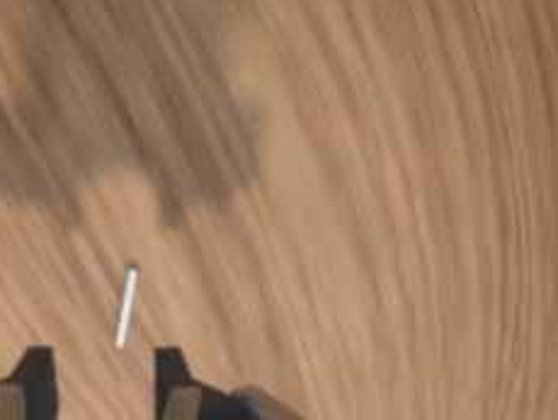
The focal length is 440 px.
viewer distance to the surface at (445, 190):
21.2 cm.
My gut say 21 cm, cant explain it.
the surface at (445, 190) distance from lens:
21.2 cm.
